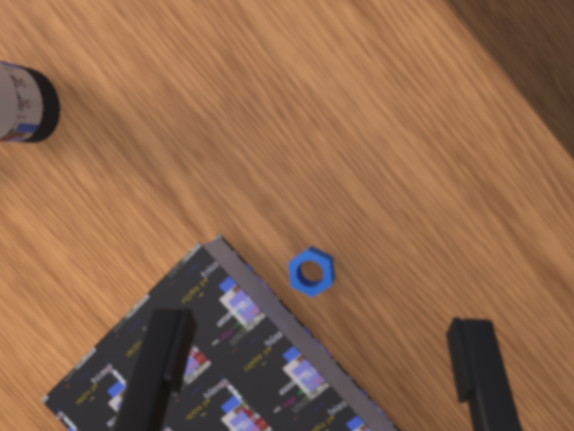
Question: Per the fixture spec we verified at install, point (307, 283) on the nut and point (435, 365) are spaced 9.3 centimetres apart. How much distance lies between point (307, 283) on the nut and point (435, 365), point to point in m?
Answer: It's 0.093 m.

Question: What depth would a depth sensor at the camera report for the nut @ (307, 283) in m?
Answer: Depth: 0.257 m.

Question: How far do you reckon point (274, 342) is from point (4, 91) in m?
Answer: 0.203 m

